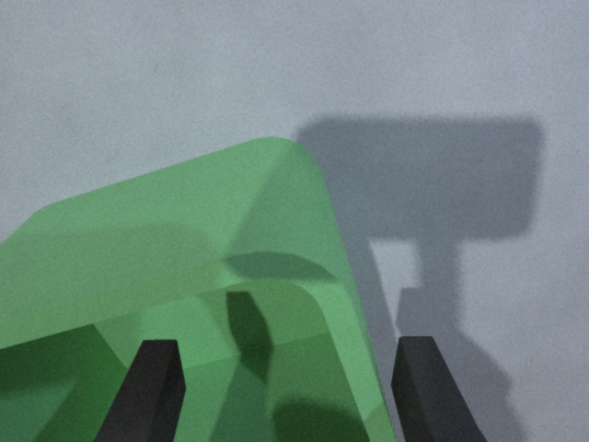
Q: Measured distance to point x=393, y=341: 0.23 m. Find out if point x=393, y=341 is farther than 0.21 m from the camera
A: Yes.
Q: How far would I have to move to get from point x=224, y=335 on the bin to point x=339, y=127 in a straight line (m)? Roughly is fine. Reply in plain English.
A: Going straight from point x=224, y=335 on the bin to point x=339, y=127 covers 0.12 m.
